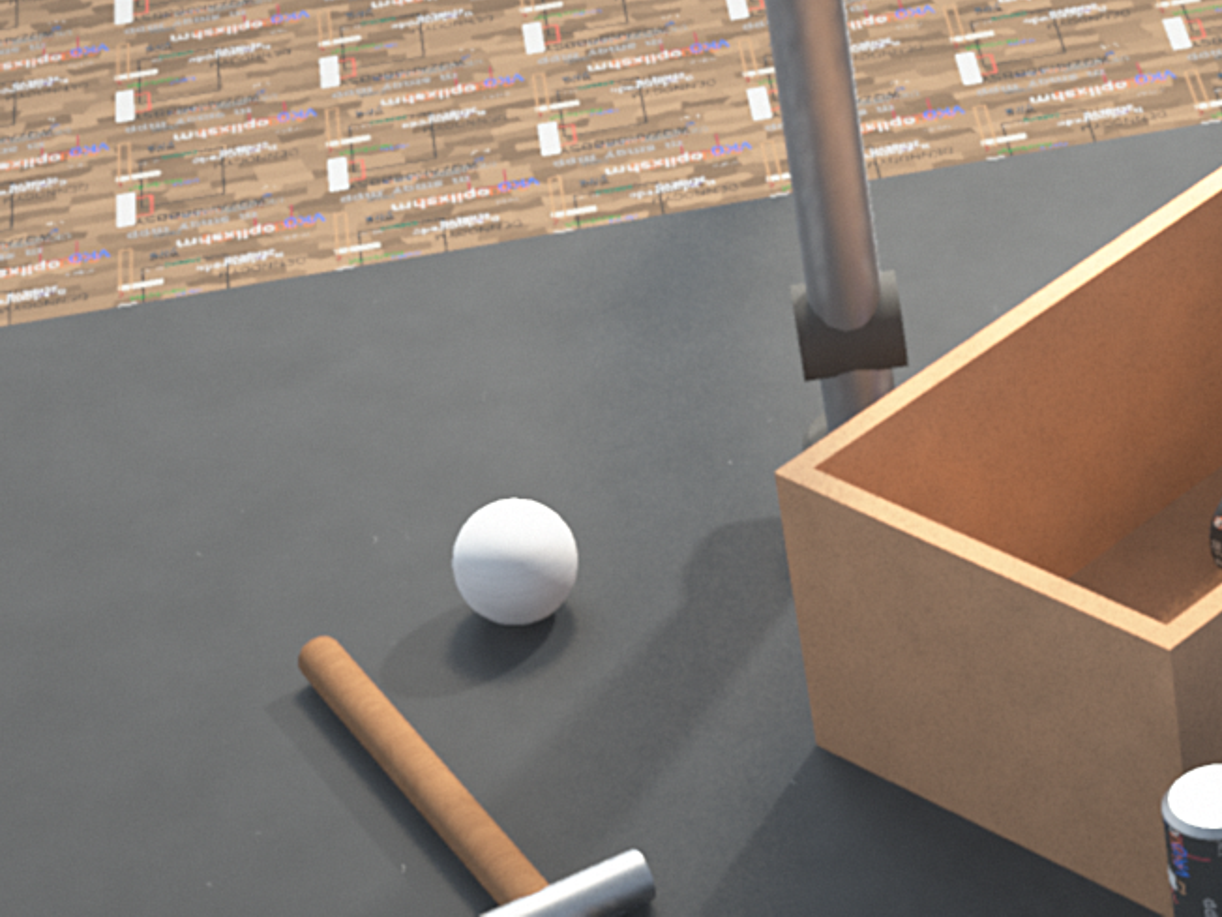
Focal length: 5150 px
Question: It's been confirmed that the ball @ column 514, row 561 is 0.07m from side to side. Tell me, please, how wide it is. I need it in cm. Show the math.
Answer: Real size ≈ 7.0 cm (your figure)
No estimate is needed, so the answer is 7.0 cm.
